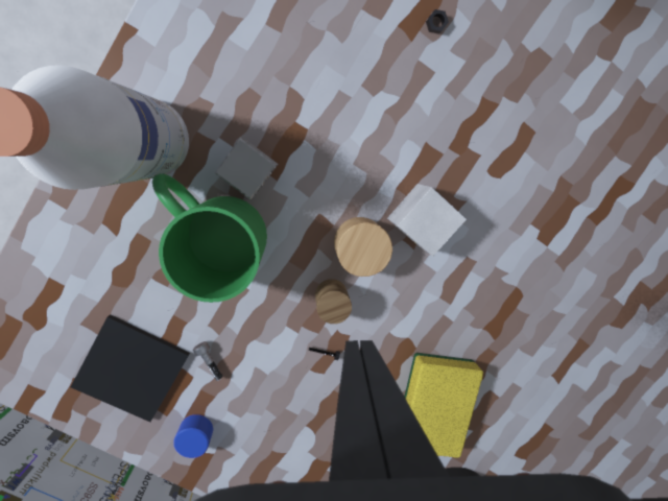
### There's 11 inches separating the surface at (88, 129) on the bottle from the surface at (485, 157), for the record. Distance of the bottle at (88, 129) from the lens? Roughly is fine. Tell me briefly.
The depth of the bottle at (88, 129) is 7 inches.

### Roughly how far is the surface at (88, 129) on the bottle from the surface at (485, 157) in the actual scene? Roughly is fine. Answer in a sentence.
From the surface at (88, 129) on the bottle to the surface at (485, 157) it is 11 inches.

